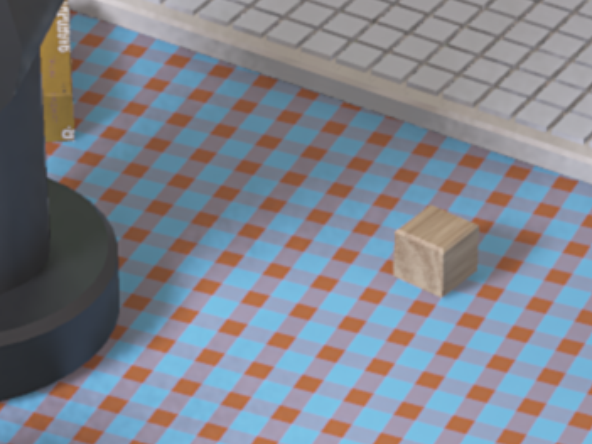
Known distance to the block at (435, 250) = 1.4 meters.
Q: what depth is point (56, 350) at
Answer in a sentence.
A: Relative to the camera, point (56, 350) sits at a depth of 1.36 meters.
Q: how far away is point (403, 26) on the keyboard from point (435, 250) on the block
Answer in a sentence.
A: A string stretched from point (435, 250) on the block to point (403, 26) on the keyboard would measure 0.18 meters.
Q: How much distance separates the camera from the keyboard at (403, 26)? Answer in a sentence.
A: The keyboard at (403, 26) is at a depth of 1.55 meters.
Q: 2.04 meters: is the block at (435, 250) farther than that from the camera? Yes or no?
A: no
